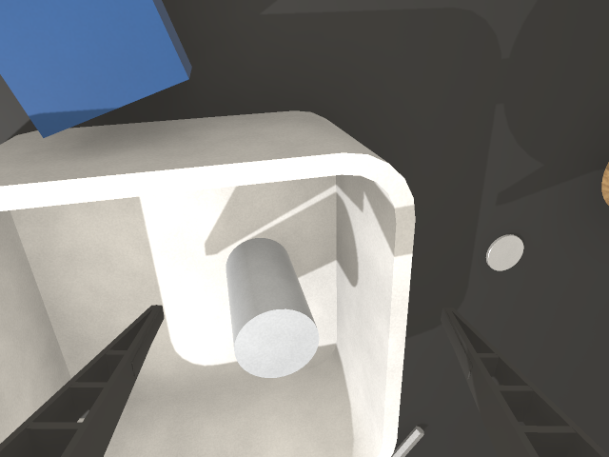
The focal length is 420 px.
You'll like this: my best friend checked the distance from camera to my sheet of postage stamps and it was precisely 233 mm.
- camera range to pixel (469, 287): 238 mm.
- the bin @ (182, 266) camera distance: 191 mm.
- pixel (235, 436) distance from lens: 197 mm.
